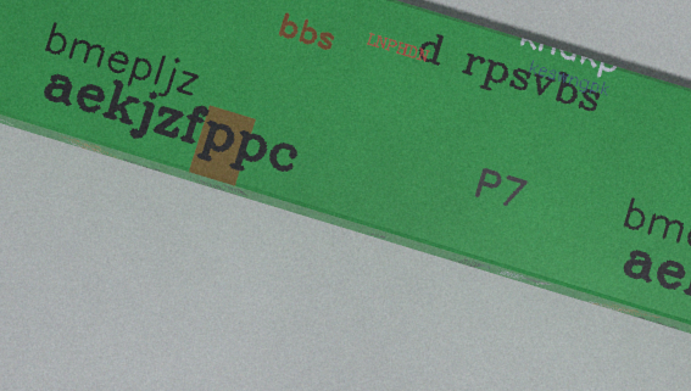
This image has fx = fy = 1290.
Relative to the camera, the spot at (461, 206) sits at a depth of 25.9 cm.
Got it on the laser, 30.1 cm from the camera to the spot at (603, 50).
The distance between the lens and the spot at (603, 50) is 30.1 cm.
